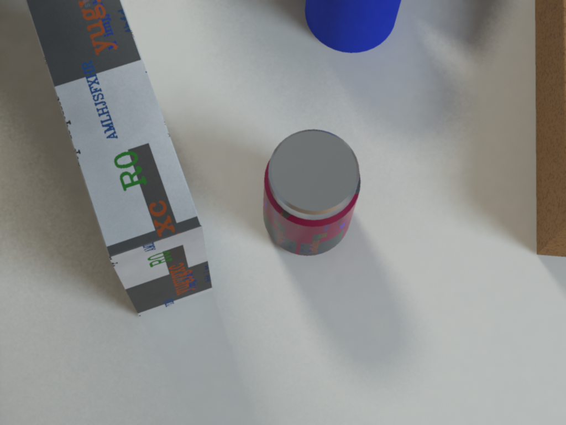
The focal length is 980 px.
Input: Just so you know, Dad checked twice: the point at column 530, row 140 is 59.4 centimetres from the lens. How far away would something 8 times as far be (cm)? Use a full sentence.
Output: Going by the figure you gave, it's 475.2 centimetres.
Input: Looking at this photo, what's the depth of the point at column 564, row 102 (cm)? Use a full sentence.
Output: The depth of the point at column 564, row 102 is 53.9 centimetres.
